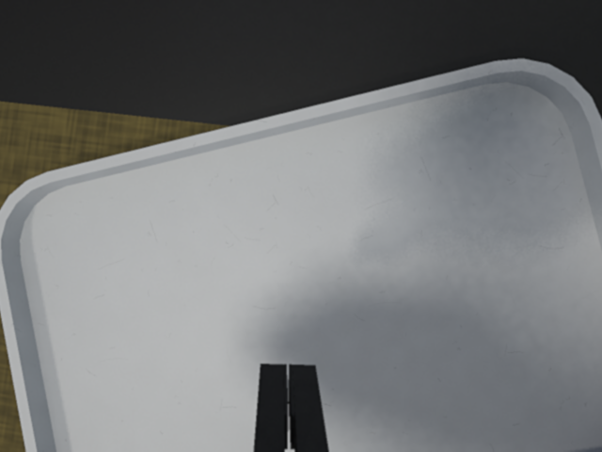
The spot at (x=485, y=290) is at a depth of 24.4 centimeters.
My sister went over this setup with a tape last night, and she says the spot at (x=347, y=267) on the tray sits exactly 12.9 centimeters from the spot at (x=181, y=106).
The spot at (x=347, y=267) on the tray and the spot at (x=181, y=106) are 12.9 centimeters apart.
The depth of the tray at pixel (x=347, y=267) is 25.4 centimeters.
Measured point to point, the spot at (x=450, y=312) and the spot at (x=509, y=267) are 3.8 centimeters apart.
